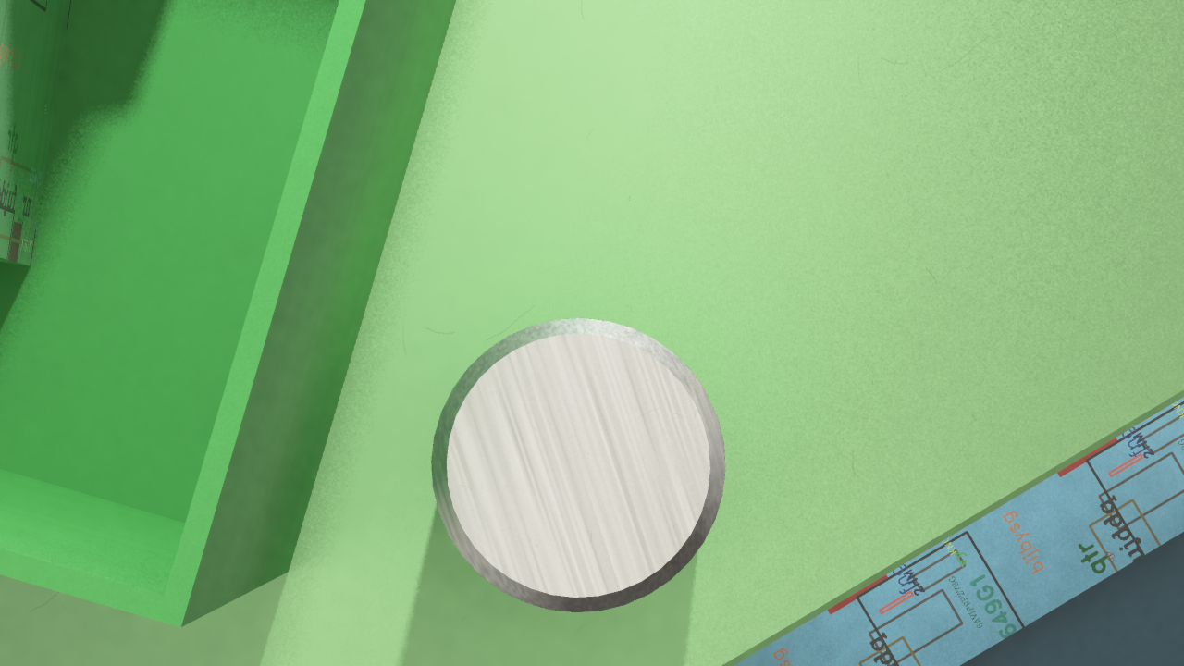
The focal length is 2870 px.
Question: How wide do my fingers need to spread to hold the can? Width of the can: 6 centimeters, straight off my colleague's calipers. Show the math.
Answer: Real size ≈ 6.0 cm (from the question)
No estimate is needed, so the answer is 6.0 cm.
